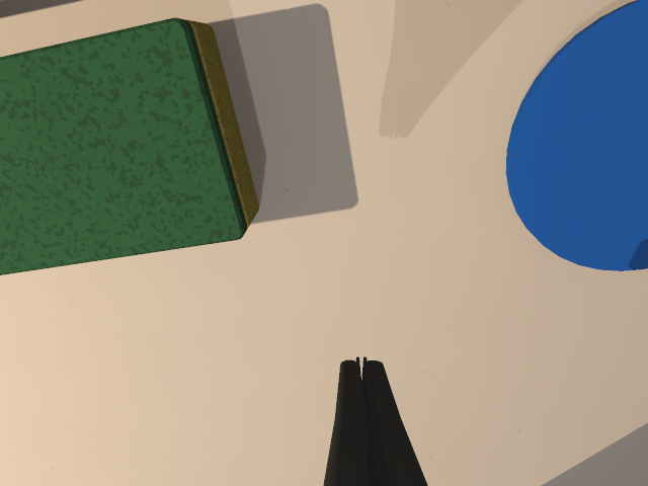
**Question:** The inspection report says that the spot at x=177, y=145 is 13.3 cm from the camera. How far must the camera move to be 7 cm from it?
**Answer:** It works out to 6.3 cm.

